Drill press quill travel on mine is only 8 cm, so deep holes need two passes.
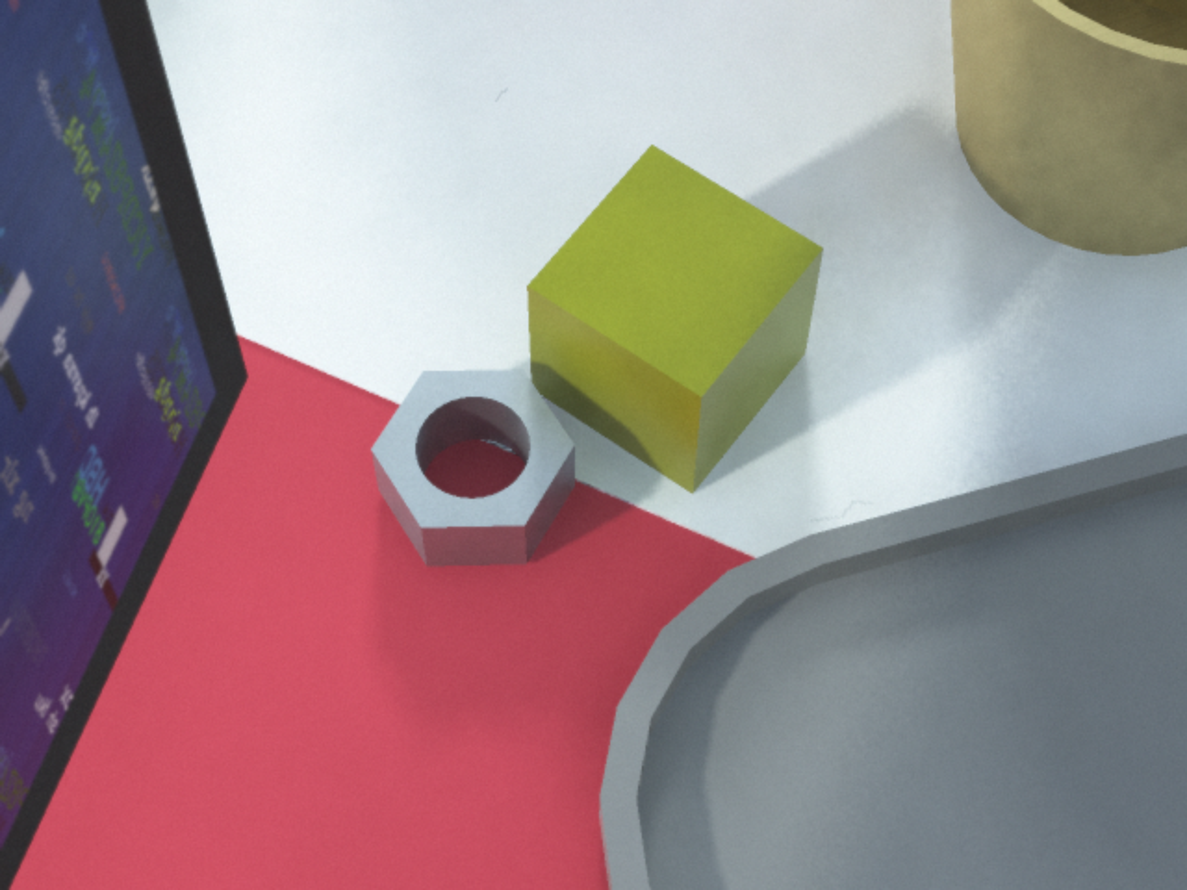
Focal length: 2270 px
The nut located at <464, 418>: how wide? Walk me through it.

Depth ≈ 41.3 cm
Opposite edges: (375, 467), (574, 467)
Size in pixels = 574 - 375 = 199 px
Physical size = depth · size in pixels / focal length = 41.3 · 199 / 2270 = 3.6 cm
